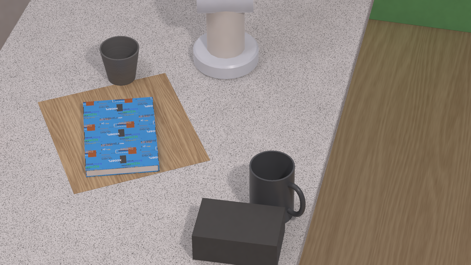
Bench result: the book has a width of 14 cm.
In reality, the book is 14 cm wide.
